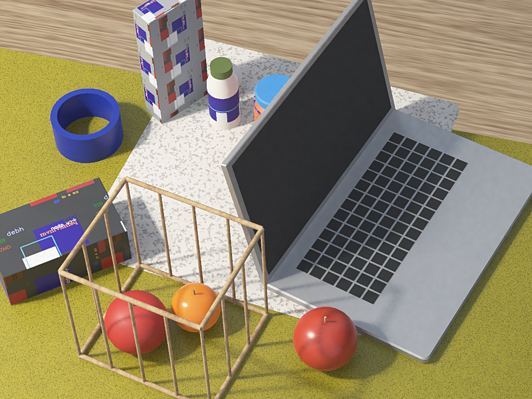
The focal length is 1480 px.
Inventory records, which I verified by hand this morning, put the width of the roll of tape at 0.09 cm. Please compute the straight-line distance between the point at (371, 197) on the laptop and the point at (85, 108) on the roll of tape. about 0.42 metres
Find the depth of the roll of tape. about 2.05 metres
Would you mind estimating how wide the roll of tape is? That 0.09 cm doesn't fit this picture. I'd estimate 0.09 metres.
